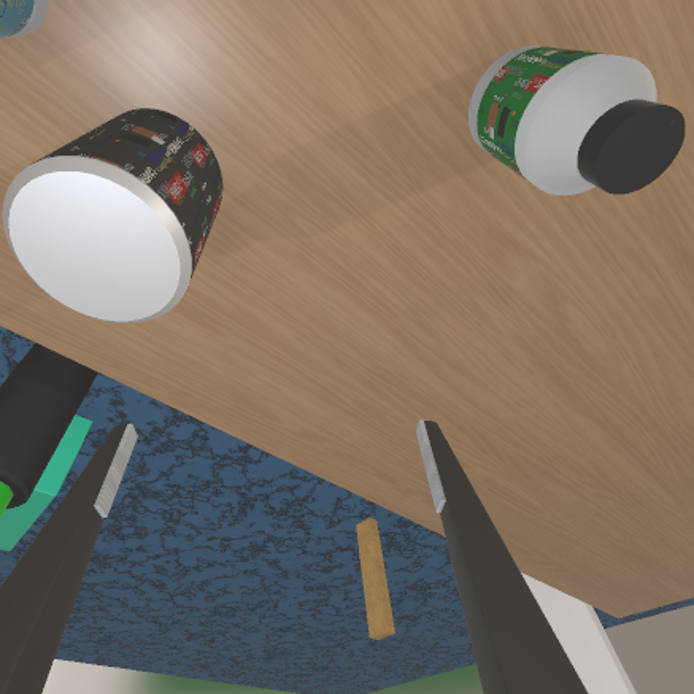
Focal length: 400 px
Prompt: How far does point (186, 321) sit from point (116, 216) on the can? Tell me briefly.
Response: I'd say 0.168 metres.

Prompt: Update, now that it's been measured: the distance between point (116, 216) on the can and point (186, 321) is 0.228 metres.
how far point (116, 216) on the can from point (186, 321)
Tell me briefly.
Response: I get 0.228 metres.

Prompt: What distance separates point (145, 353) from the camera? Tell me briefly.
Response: 0.444 metres.

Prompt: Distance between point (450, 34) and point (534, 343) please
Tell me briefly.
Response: 0.328 metres

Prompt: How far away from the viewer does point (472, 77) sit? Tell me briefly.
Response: That's 0.321 metres.

